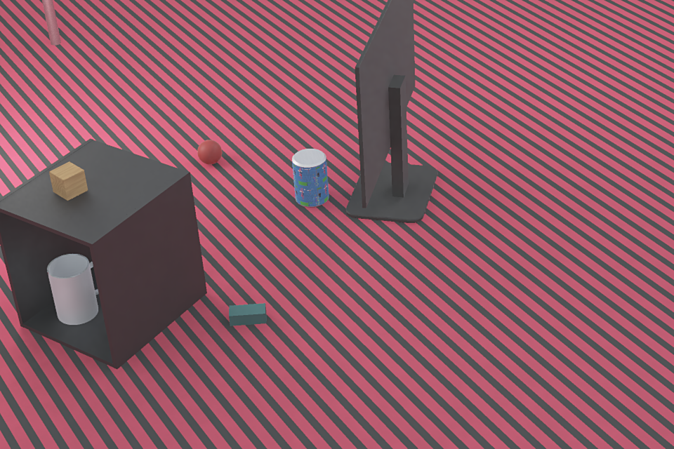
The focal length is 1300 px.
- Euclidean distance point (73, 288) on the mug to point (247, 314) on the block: 34 cm.
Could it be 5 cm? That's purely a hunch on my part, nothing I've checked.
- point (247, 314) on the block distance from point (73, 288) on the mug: 34 cm.
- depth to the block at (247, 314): 250 cm.
